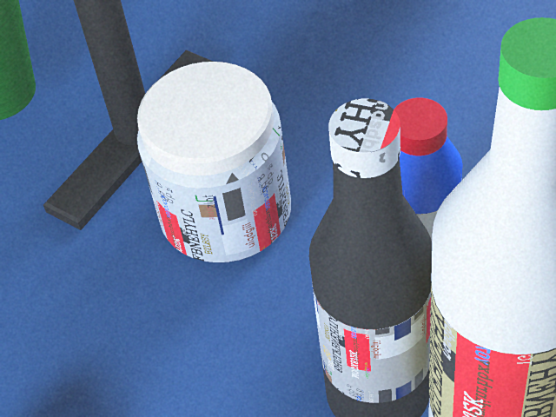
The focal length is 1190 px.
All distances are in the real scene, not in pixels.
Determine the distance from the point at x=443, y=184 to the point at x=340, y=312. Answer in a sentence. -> Taking depth into account, the point at x=443, y=184 and the point at x=340, y=312 are 11.7 centimetres apart.
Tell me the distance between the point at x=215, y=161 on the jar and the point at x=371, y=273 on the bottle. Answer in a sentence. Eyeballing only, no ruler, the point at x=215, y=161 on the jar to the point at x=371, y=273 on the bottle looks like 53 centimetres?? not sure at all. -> A straight line from the point at x=215, y=161 on the jar to the point at x=371, y=273 on the bottle would be 15.5 centimetres long.
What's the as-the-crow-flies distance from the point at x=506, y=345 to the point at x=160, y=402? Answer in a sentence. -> The segment joining the point at x=506, y=345 and the point at x=160, y=402 has a length of 24.9 centimetres.
